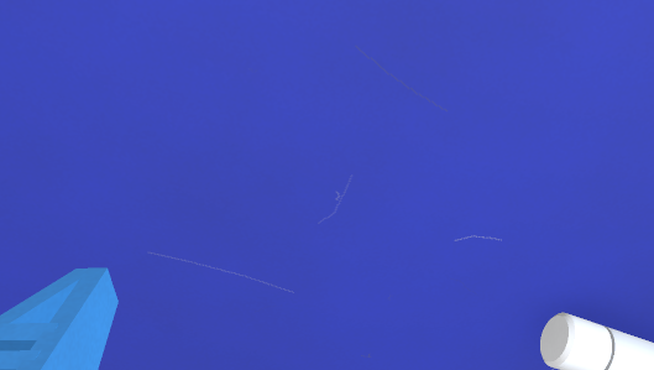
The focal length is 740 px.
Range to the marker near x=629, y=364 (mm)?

Somewhere near 166 millimetres.

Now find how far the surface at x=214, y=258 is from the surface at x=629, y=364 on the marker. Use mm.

Just about 97 millimetres.

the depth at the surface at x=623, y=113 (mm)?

Its depth is about 139 millimetres.

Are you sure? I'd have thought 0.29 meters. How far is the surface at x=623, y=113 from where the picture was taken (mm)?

Around 139 millimetres.

